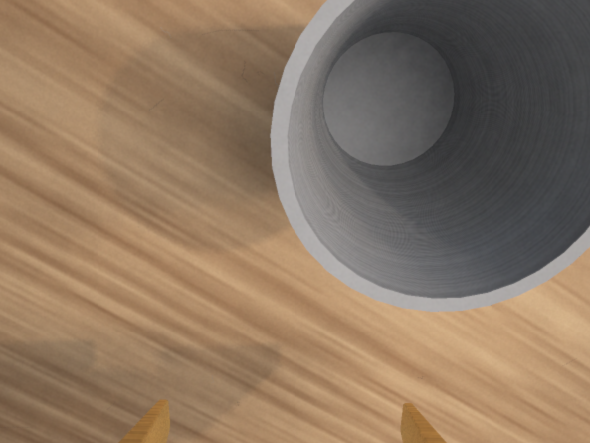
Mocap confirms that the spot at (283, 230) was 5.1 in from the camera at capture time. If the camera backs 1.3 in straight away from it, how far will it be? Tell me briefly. That would be 6.4 in.
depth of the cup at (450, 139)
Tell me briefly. In camera coordinates, the cup at (450, 139) has a depth of 4.5 in.
